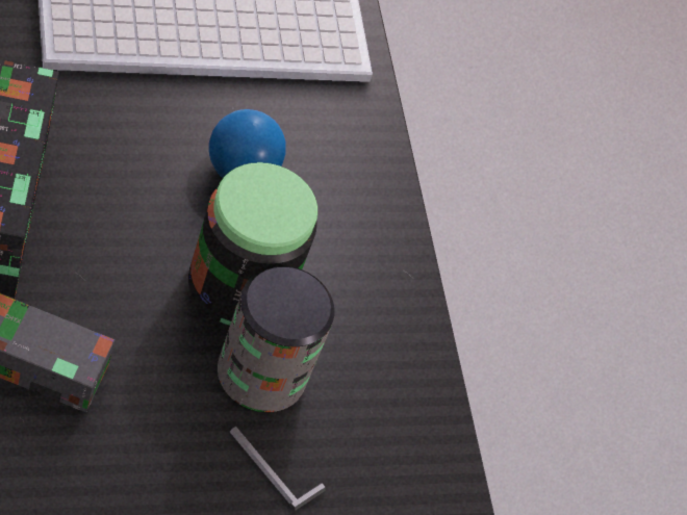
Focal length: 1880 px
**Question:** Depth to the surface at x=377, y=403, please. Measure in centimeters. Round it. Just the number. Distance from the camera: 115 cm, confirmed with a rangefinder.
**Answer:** 115

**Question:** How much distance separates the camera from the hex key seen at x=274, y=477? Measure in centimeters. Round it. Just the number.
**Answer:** 110

